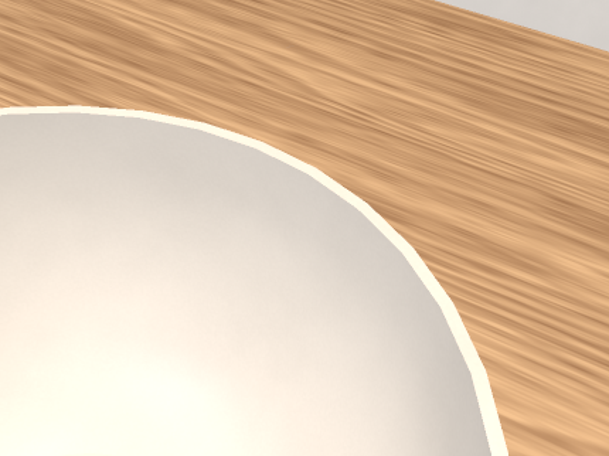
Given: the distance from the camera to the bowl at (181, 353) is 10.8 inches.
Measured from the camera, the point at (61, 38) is 18.7 inches away.
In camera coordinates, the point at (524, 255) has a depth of 13.4 inches.
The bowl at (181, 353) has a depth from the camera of 10.8 inches.
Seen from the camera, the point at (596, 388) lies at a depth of 11.4 inches.
